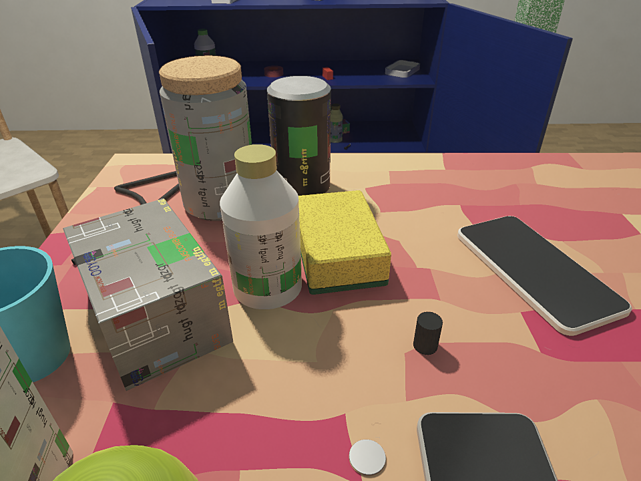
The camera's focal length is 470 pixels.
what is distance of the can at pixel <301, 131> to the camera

~48.3 centimetres.

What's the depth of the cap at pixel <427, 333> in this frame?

~34.4 centimetres.

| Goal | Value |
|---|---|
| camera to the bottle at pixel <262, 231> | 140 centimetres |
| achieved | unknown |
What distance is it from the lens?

~35 centimetres.

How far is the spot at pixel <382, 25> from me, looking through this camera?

~163.5 centimetres.

